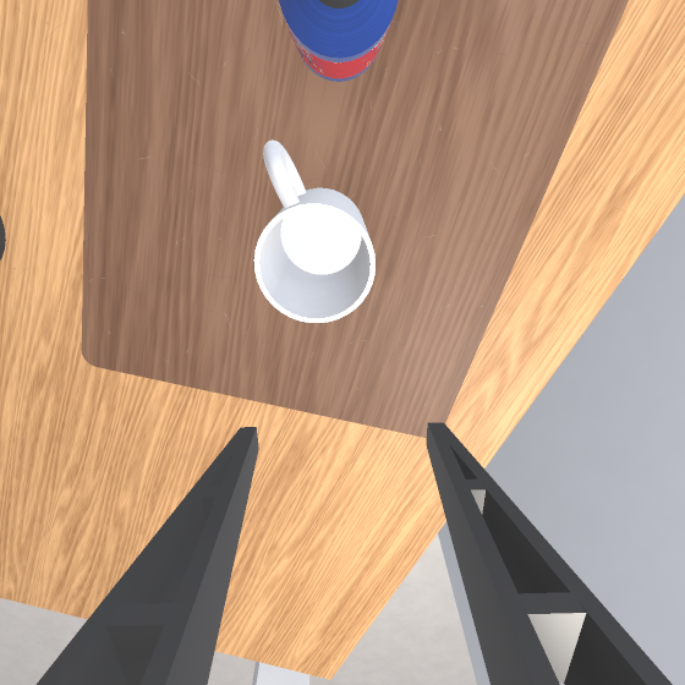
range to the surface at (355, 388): 393 millimeters
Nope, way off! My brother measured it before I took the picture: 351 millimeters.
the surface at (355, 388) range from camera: 351 millimeters
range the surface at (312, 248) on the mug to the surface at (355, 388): 119 millimeters
